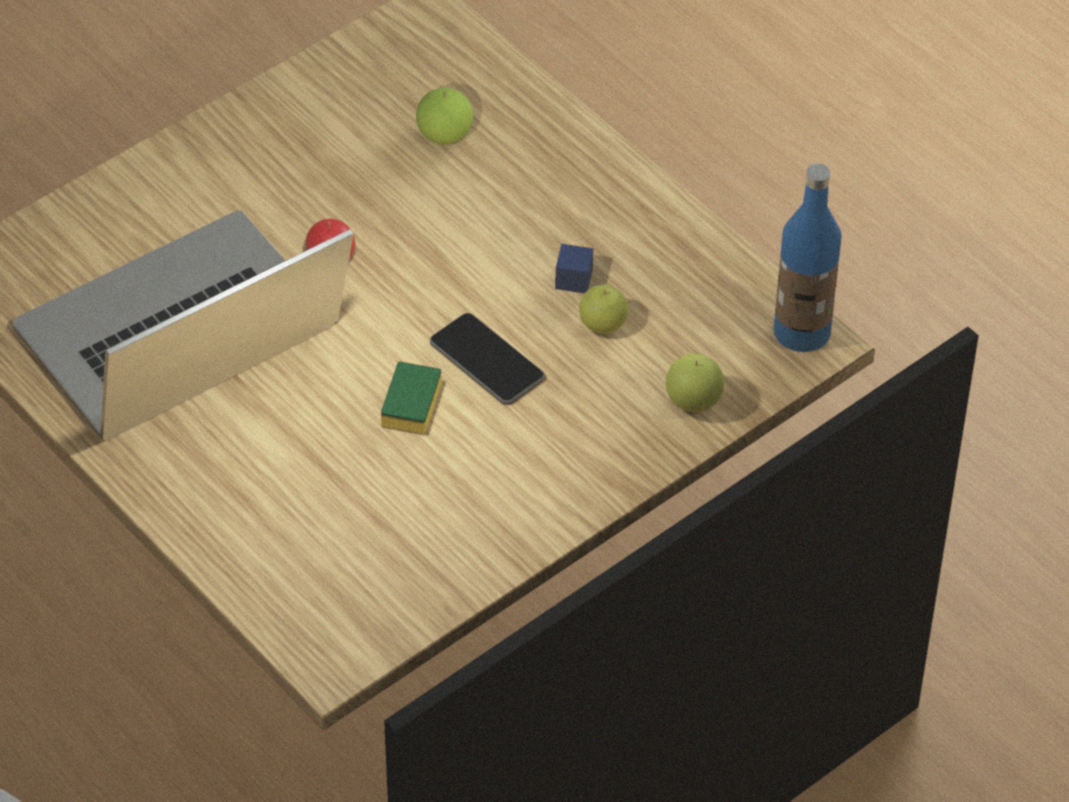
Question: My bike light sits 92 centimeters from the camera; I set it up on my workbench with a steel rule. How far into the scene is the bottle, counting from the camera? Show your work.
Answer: Physical size: about 7.4 cm
Edges: (780, 254), (838, 260)
Size in the image = sqrt((838 - 780)^2 + (260 - 254)^2) = 58 px
Focal length: about 3460 px
Depth = focal length * physical size / size in the image = 3460 * 7.4 / 58 = 441.4 cm
